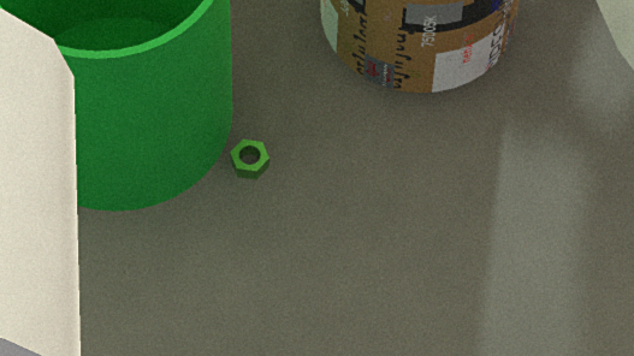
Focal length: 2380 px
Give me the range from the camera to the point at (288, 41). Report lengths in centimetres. 92
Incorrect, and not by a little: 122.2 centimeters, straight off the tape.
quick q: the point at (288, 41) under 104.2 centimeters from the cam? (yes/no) no
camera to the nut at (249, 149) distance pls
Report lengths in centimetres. 118.4
